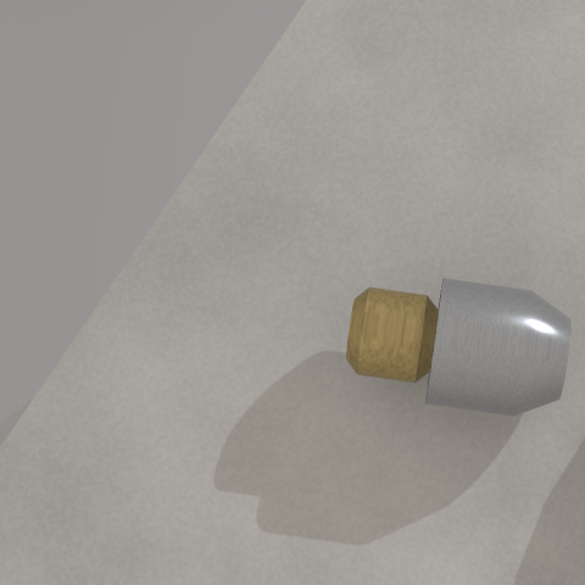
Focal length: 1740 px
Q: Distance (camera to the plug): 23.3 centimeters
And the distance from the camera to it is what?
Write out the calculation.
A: Depth ≈ 23.3 cm (from the question)
So the depth is 23.3 cm.
